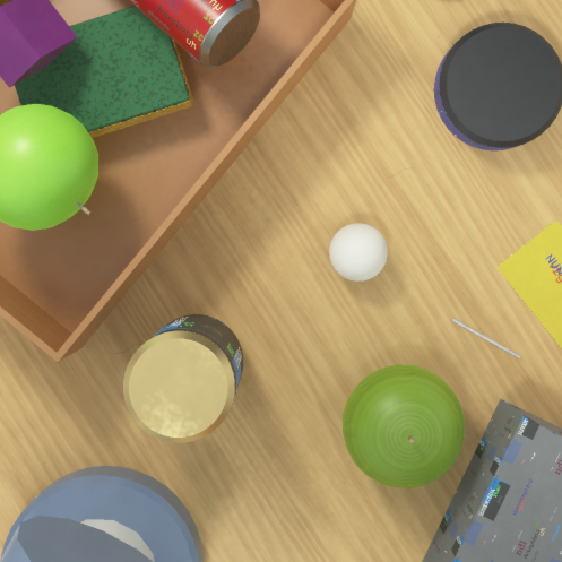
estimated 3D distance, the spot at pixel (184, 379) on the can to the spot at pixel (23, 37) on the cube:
230 millimeters.
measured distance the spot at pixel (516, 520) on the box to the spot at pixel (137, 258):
293 millimeters.
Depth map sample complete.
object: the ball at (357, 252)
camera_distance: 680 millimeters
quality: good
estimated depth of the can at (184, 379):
602 millimeters.
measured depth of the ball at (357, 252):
680 millimeters.
